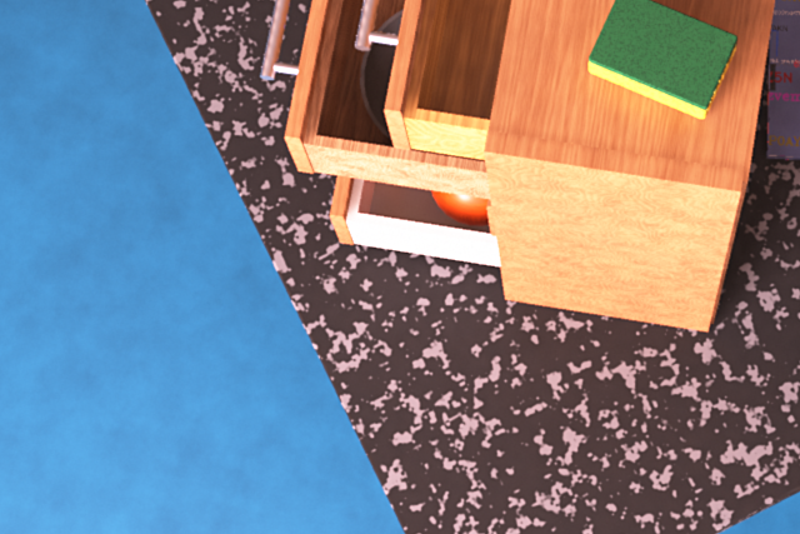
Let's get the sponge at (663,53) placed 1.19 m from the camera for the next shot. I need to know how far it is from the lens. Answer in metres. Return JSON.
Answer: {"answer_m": 1.65}
